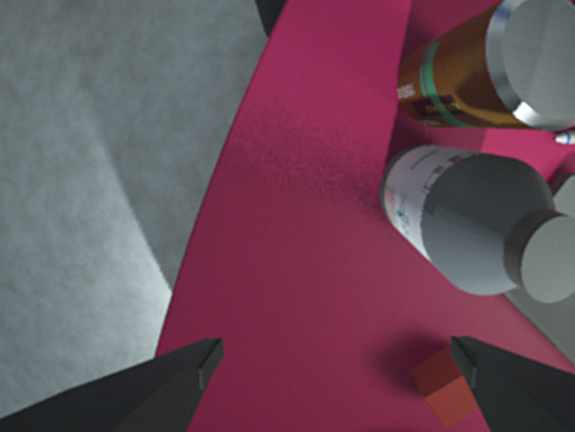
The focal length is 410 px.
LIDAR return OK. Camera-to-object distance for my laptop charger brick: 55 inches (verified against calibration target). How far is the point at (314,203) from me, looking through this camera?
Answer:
10.3 inches
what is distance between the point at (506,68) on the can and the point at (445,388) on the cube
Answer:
8.5 inches
